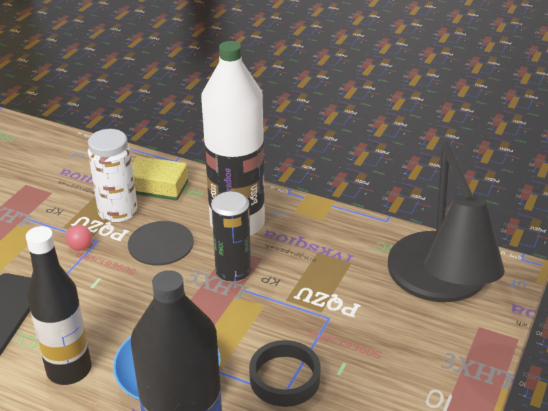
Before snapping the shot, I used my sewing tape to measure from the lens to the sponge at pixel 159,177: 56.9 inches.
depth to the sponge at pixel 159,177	56.9 inches
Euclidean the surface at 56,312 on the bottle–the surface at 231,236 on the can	11 inches
